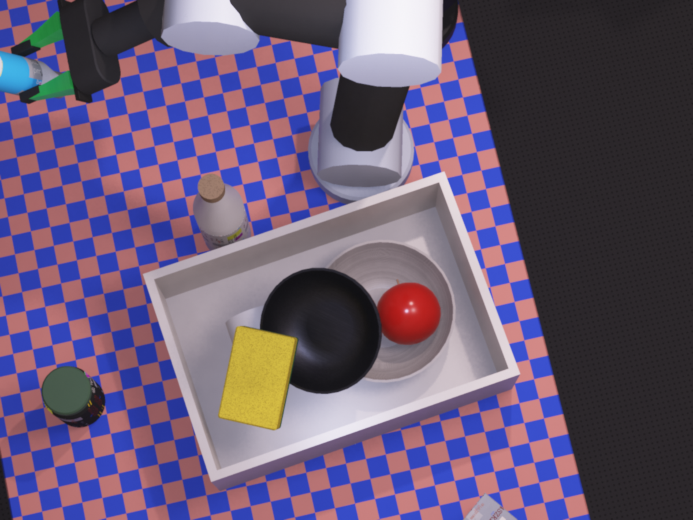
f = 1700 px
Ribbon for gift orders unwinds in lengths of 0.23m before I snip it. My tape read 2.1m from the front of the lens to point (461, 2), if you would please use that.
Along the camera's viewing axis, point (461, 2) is 2.1m out.
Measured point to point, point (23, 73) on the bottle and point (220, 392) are 0.34m apart.
